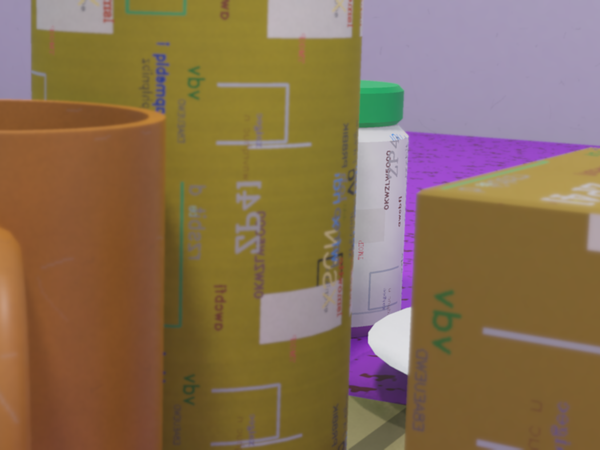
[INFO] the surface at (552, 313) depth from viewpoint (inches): 8
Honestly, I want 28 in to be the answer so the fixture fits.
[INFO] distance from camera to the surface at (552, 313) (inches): 8
